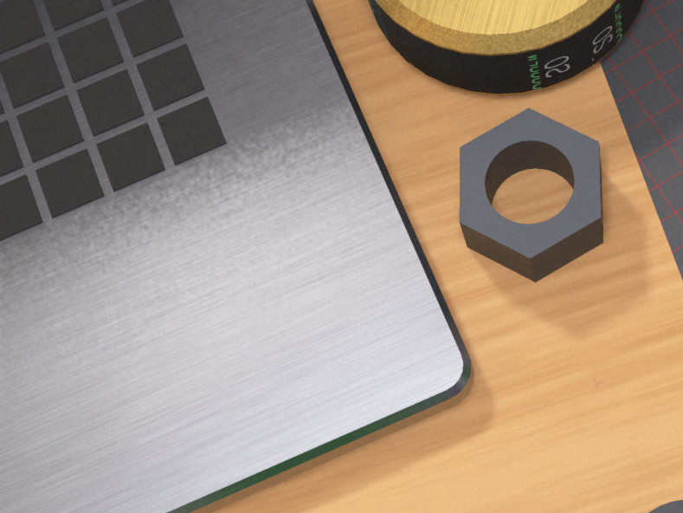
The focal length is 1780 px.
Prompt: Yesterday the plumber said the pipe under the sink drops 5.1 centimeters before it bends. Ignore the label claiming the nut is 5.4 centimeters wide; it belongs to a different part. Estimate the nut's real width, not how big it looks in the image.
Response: 3.9 centimeters.

